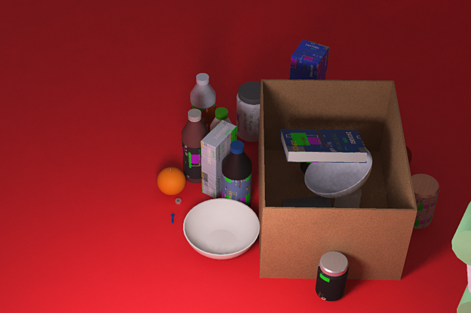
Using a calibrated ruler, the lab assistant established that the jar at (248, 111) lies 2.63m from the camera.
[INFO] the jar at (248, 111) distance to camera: 2.63m
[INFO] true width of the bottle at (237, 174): 0.08m
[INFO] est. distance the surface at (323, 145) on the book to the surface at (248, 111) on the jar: 0.35m
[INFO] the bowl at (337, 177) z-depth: 2.48m
